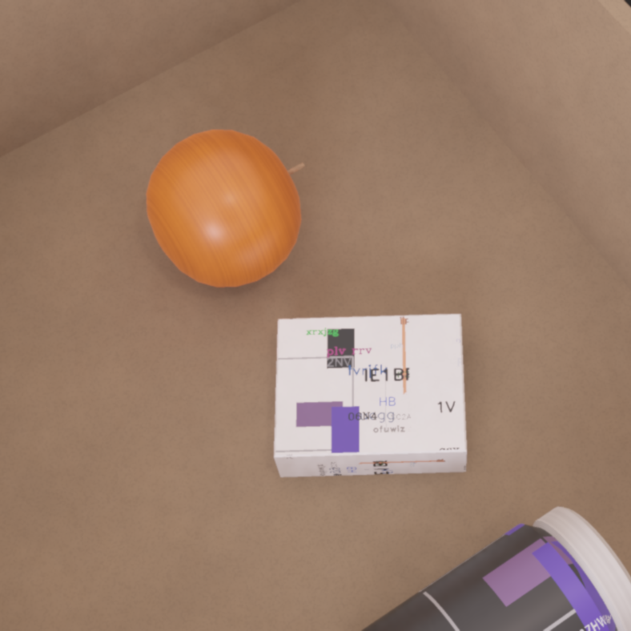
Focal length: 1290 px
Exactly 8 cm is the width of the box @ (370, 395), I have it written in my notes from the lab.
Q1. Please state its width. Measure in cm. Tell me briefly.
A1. From what you told me, 8 cm.

